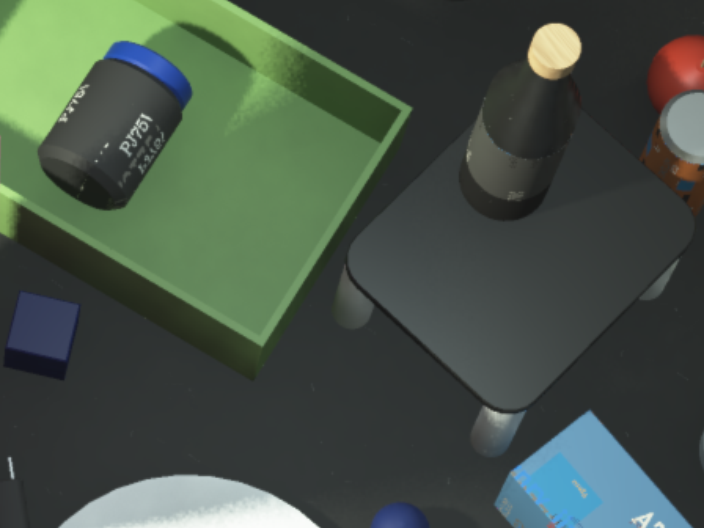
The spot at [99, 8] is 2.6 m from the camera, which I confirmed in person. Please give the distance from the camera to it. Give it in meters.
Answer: The stated value is 2.6 m.
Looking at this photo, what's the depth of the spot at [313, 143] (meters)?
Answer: The camera is 2.59 m from the spot at [313, 143].
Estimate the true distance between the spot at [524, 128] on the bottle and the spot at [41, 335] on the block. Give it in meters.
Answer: I get 0.33 m.
